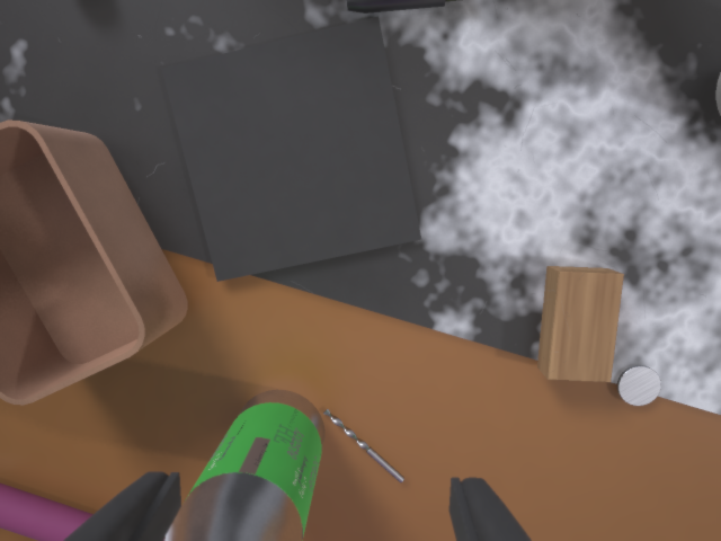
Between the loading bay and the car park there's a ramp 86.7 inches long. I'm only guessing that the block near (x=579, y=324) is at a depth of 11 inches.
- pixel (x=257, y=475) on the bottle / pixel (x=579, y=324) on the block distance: 5.6 inches
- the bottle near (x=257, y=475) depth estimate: 6.8 inches
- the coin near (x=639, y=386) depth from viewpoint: 9.1 inches
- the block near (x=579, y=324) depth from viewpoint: 8.4 inches
